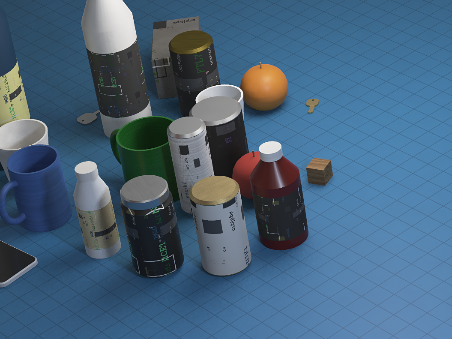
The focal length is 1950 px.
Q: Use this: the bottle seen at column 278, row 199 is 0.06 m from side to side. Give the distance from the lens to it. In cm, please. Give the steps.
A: Actual size = 6.0 cm (your figure)
Edge pixels: (253, 199), (302, 191)
Size in the image = √((302 − 253)² + (199 − 191)²) = 50 px
Distance from the camera = focal length × actual size ÷ size in the image = 1950 × 6.0 ÷ 50 = 234.0 cm
